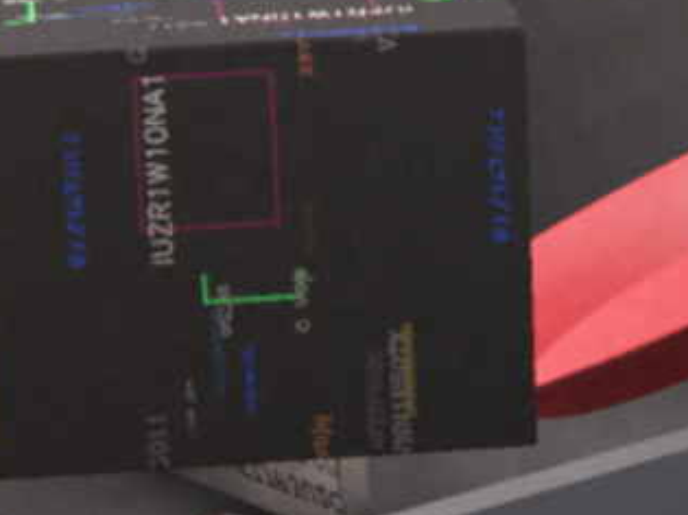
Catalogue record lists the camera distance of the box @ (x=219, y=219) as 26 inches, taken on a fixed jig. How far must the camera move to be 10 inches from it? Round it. 16 inches.
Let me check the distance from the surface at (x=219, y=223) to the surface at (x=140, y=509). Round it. 6 inches.
